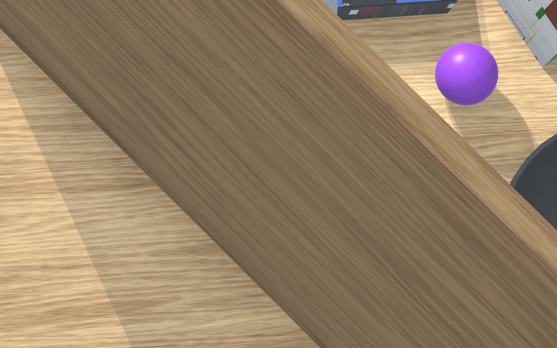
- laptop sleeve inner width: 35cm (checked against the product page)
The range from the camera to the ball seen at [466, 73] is 110.7cm.
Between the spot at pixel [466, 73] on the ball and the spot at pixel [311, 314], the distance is 19.8cm.
